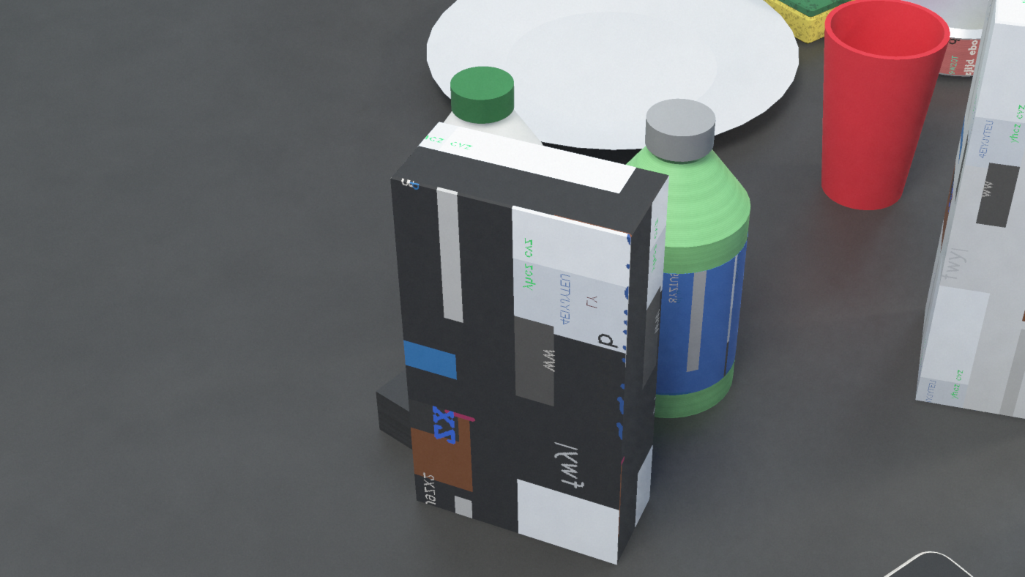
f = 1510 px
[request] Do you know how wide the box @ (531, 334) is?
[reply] 0.104 m.
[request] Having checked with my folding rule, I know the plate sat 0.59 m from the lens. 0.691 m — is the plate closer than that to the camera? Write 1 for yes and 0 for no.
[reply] 1
